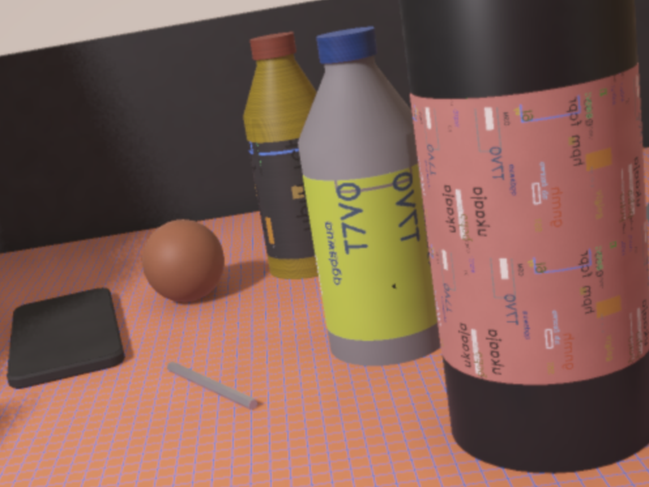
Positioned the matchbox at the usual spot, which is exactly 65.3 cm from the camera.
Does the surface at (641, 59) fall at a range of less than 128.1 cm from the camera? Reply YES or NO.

YES

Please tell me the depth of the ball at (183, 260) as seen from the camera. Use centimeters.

64.8 cm

